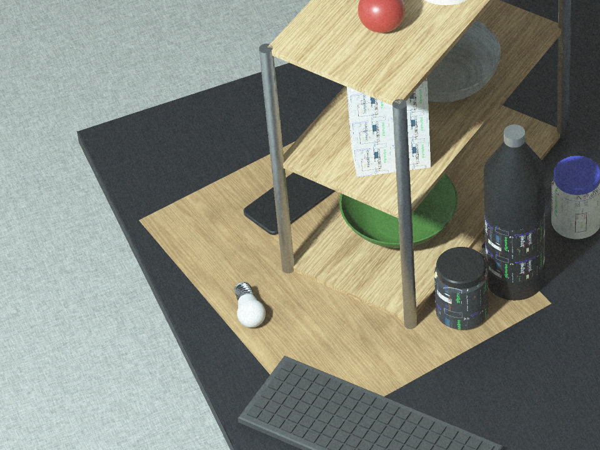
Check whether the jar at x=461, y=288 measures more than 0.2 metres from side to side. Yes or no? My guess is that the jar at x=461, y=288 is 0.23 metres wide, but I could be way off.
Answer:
no
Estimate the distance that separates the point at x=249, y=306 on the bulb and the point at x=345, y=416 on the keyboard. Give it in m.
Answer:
About 0.24 metres.
